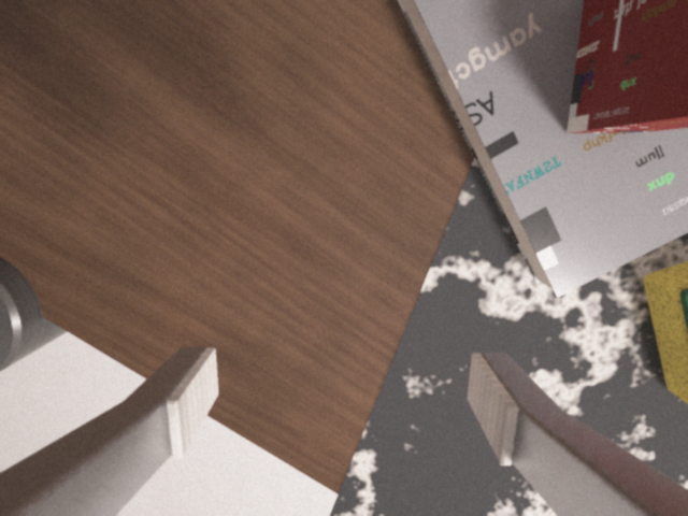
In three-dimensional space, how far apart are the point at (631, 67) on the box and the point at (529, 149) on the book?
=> 0.057m
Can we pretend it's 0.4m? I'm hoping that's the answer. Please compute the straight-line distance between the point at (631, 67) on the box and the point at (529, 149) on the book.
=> 0.057m
